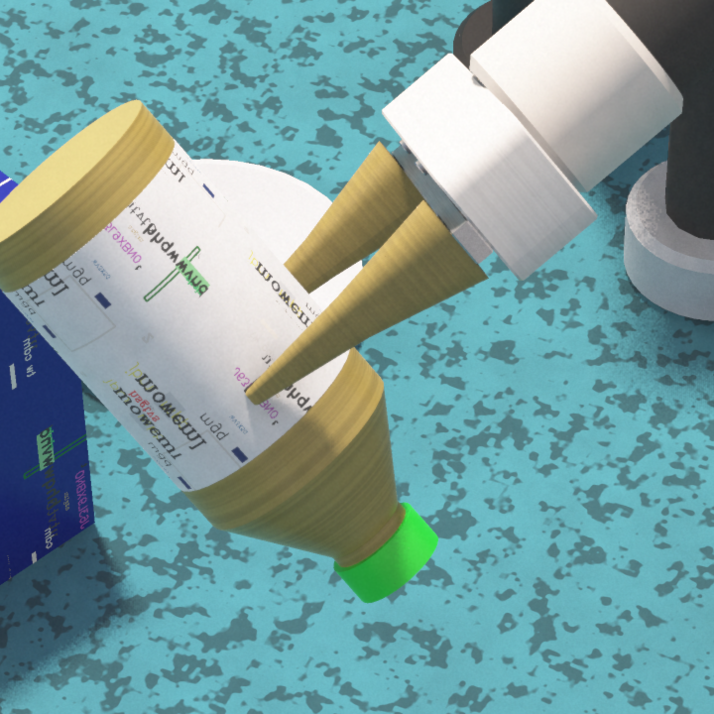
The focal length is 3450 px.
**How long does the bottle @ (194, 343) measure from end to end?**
About 164mm.

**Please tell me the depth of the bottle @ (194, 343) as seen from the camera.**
Its depth is about 982mm.

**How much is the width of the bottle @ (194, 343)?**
I'd put it at 66mm.

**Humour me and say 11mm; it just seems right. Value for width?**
Around 66mm, I'd say.

